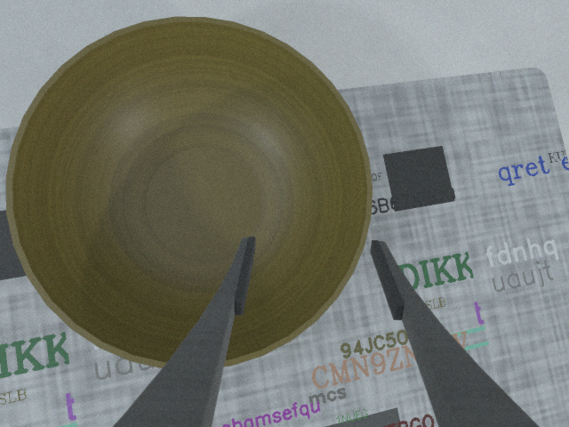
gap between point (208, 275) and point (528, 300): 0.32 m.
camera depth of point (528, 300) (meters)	0.42
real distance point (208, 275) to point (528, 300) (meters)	0.32
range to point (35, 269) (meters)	0.27
